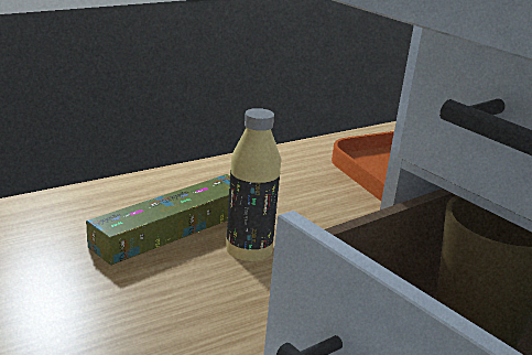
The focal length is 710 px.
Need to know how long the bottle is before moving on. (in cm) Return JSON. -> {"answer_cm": 16.9}
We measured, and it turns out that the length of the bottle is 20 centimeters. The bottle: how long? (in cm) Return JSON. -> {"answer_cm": 20}
